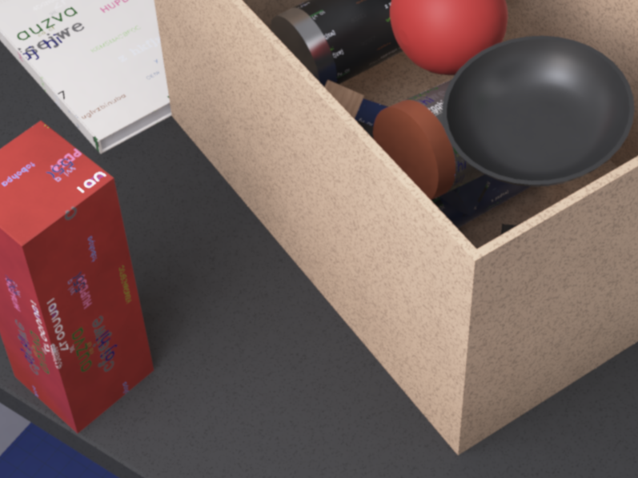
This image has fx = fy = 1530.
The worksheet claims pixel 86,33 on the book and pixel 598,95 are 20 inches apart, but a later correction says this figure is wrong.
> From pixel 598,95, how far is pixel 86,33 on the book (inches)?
roughly 18.5 inches
